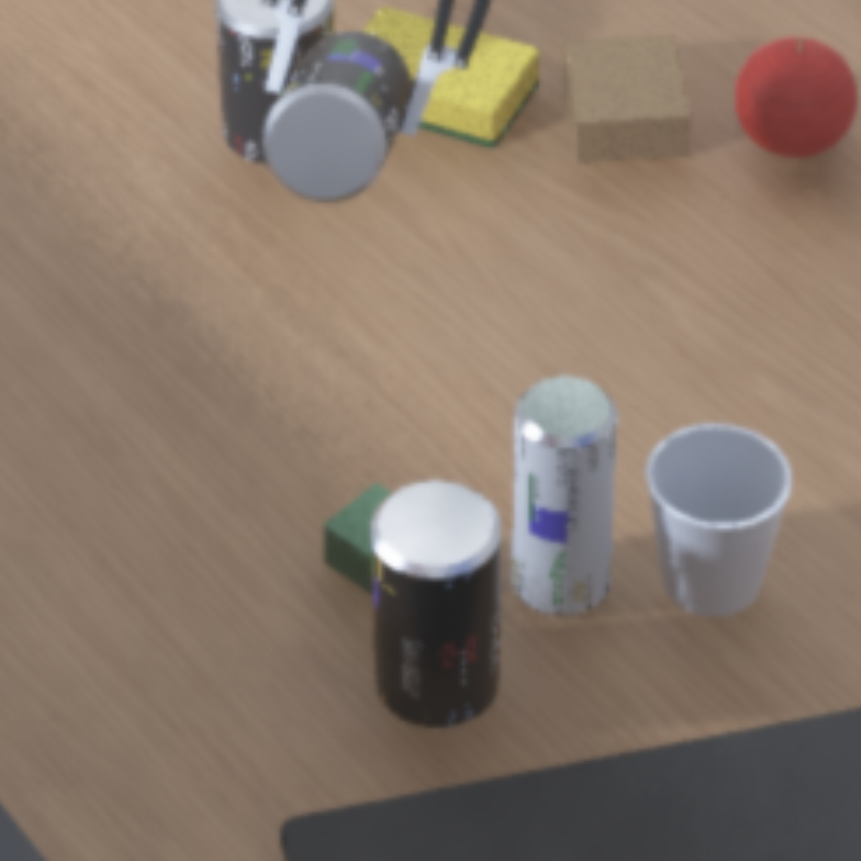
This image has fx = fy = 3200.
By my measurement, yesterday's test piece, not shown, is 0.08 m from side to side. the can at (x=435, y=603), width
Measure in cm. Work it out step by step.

Depth ≈ 162.0 cm
Opposite edges: (372, 605), (498, 605)
Apparent span = 498 - 372 = 126 px
Physical span = depth × apparent span / focal length = 162.0 × 126 / 3200 = 6.4 cm
